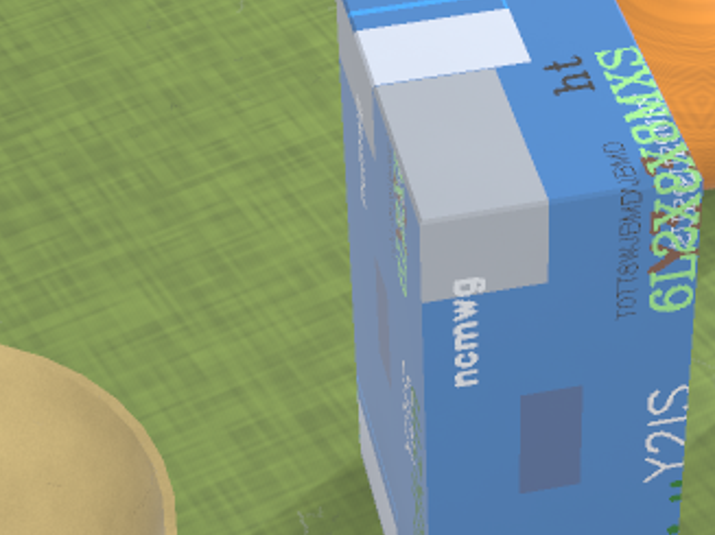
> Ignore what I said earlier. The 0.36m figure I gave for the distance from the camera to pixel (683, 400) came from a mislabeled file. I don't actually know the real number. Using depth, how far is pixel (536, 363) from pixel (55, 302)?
0.239m
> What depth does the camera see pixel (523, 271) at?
0.537m
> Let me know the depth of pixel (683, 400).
0.573m
